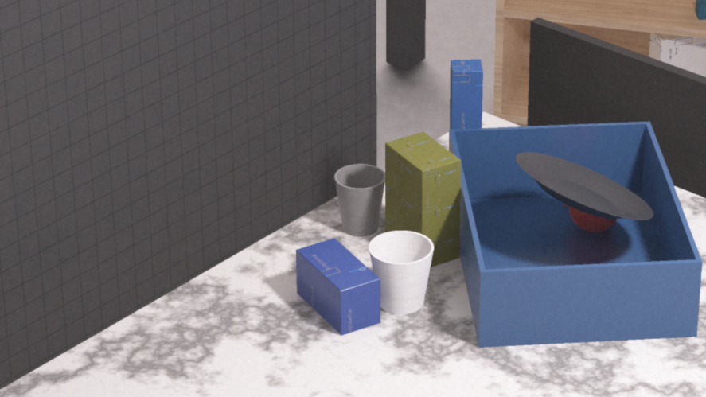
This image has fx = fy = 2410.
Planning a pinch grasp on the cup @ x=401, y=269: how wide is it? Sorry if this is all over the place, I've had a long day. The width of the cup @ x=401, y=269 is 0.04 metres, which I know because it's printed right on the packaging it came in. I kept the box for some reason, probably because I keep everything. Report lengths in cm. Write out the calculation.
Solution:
True span = 4.0 cm (from the question)
There's nothing to calculate: the width is 4.0 cm.
